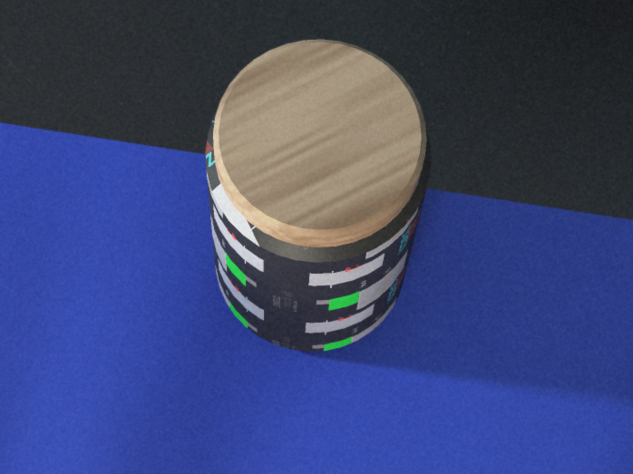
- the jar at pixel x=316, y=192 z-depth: 59cm
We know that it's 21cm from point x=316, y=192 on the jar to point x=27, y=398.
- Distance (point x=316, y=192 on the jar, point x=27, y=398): 21cm
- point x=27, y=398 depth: 78cm
